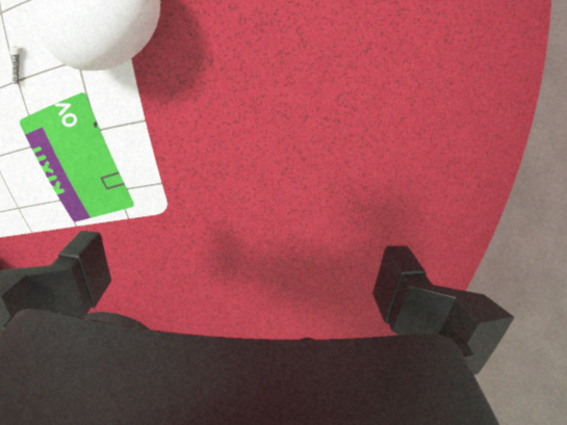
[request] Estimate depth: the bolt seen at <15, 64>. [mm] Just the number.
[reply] 117
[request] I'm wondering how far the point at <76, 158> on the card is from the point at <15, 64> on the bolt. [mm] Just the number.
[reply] 73
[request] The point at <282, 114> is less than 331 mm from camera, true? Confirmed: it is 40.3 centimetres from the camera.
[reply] No.
